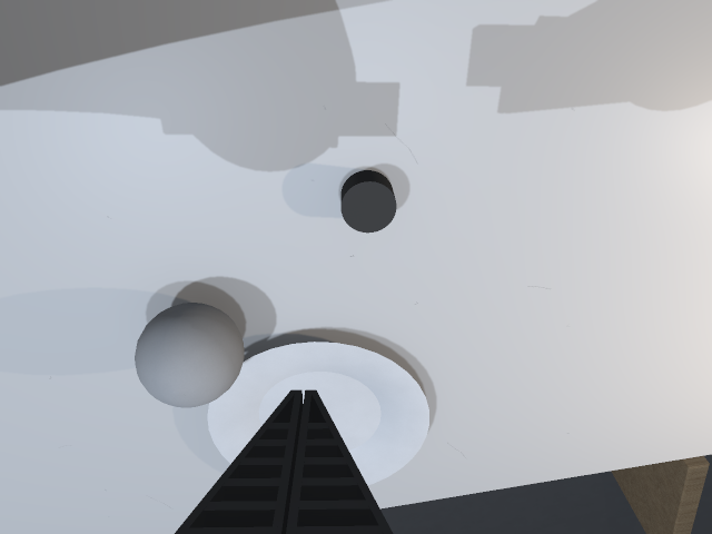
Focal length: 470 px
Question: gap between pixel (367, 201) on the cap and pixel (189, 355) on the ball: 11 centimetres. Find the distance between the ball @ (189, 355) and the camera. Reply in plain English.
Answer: The depth is 21.9 centimetres.

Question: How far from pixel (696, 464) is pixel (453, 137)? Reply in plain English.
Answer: I get 108 centimetres.

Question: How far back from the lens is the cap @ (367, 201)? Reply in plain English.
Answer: The camera is 21.5 centimetres from the cap @ (367, 201).

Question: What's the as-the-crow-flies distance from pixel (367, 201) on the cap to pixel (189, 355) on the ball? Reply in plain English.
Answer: Straight line: 11 centimetres.

